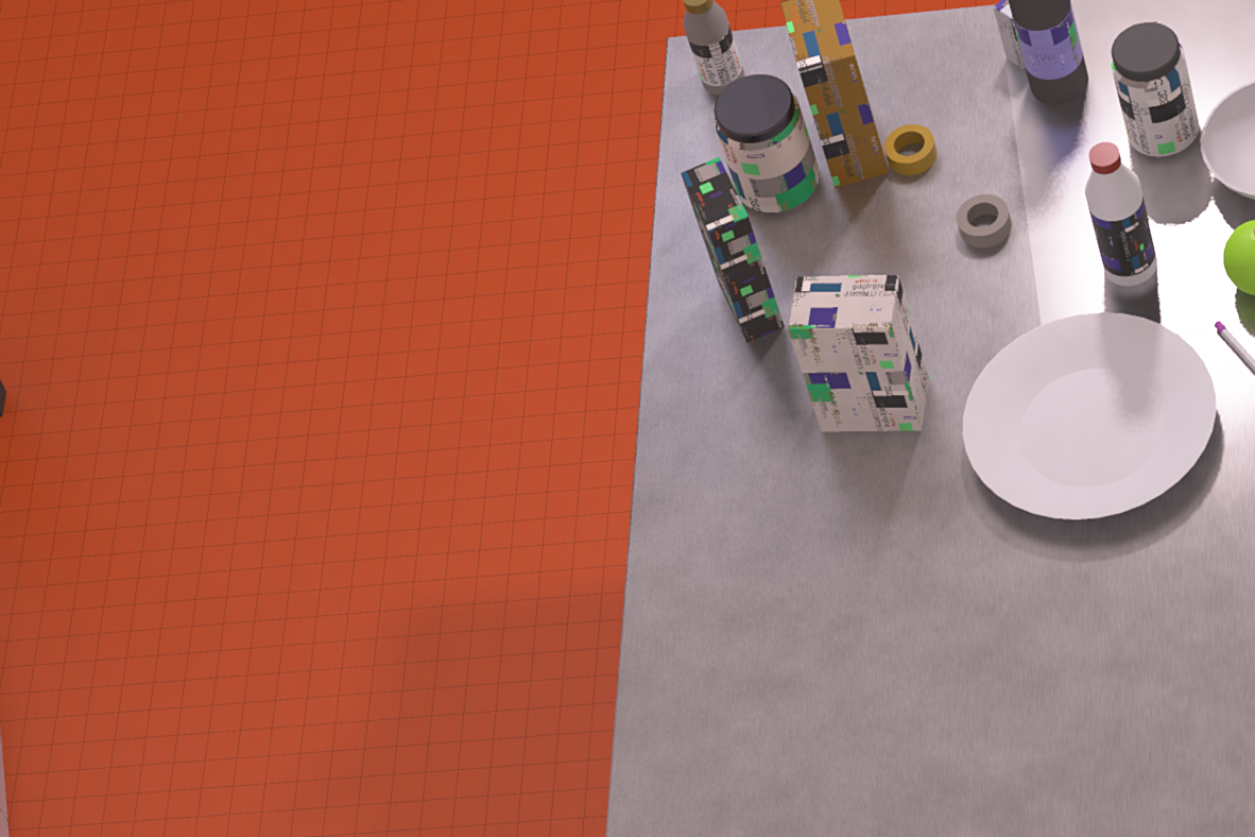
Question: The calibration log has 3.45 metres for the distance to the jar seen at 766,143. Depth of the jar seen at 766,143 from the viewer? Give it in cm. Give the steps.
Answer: Distance from the camera ≈ 345.0 cm, as given
There's nothing to calculate: the depth is 345.0 cm.
